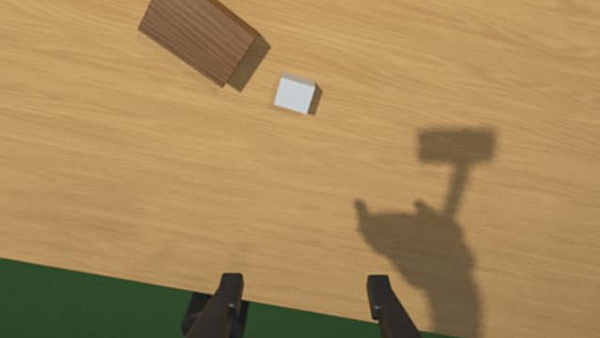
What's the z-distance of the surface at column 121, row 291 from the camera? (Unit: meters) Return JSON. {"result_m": 1.376}
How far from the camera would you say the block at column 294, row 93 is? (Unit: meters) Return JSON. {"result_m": 0.28}
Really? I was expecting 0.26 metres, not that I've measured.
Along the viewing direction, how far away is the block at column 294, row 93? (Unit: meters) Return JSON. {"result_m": 0.28}
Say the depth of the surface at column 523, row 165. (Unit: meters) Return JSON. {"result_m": 0.333}
